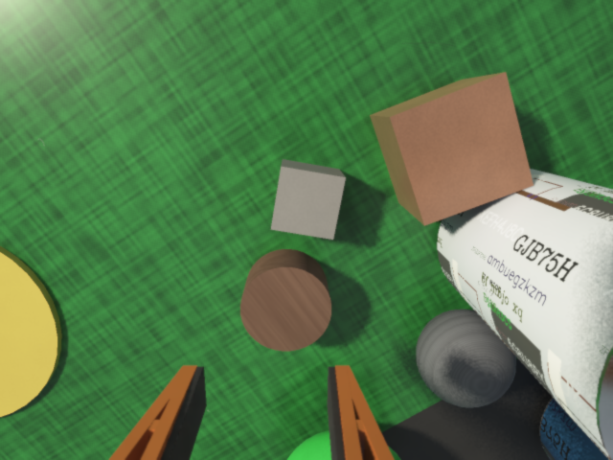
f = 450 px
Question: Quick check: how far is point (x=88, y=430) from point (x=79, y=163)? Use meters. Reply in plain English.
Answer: My estimate is 0.139 m.

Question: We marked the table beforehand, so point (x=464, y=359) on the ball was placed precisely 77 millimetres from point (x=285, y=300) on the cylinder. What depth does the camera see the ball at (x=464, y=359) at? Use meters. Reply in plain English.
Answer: It's 0.183 m away.

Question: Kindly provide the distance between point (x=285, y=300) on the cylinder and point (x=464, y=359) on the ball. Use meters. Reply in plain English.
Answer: 0.077 m

